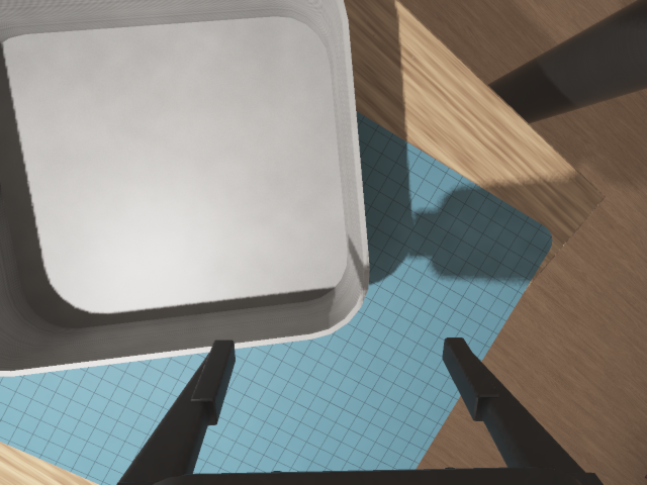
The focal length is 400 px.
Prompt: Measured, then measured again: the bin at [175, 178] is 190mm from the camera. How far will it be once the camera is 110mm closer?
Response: 80mm

